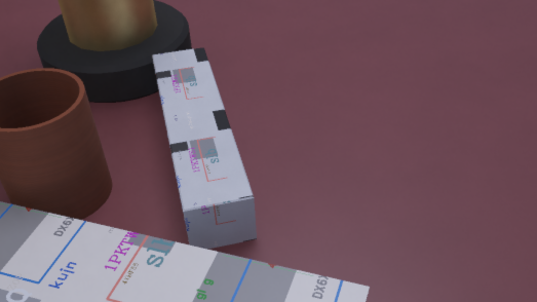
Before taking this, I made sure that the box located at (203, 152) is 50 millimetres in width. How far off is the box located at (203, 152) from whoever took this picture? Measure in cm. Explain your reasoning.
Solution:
Actual span = 5.0 cm (your figure)
Endpoints: (172, 153), (234, 141)
Span in pixels = sqrt((234 - 172)^2 + (153 - 141)^2) = 63 px
Focal length: about 590 px
Depth = focal length * actual span / span in pixels = 590 * 5.0 / 63 = 46.8 cm
